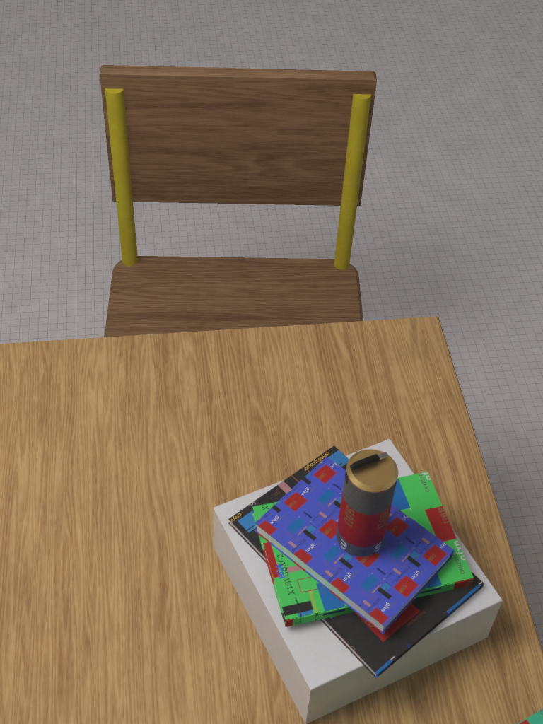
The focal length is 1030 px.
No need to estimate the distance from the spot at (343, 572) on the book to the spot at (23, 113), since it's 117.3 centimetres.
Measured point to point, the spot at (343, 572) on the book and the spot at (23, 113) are 117.3 centimetres apart.
